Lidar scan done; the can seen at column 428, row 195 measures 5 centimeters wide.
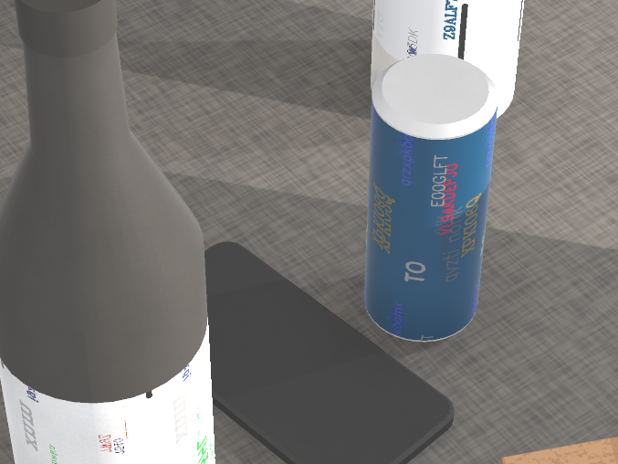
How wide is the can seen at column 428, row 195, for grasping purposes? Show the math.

True size = 5.0 cm (given)
No estimate is needed, so the answer is 5.0 cm.
